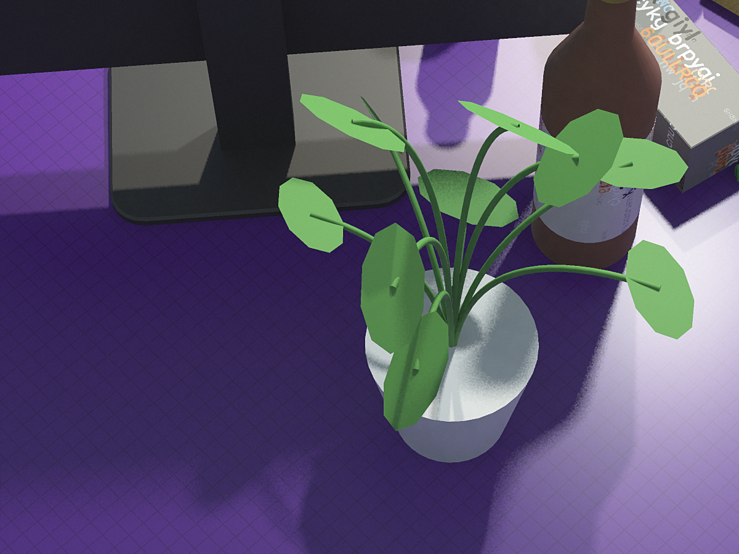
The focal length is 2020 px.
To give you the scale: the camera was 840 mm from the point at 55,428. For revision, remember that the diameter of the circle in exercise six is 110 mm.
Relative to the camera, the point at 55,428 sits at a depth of 840 mm.
